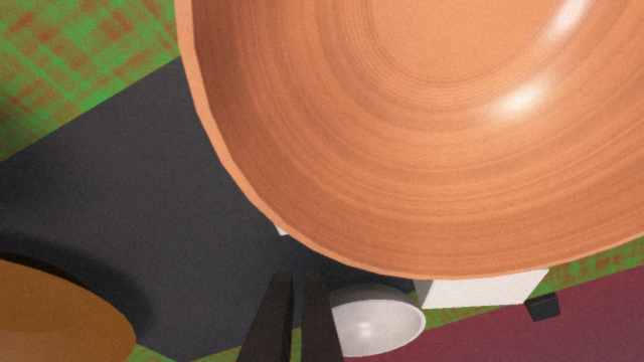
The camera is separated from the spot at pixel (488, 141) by 158 mm.
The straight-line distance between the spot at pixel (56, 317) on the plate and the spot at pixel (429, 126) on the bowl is 287 mm.
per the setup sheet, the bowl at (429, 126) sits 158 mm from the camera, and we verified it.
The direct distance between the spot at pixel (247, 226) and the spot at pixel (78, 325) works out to 168 mm.
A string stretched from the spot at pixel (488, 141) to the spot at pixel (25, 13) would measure 187 mm.
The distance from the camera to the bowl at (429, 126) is 158 mm.
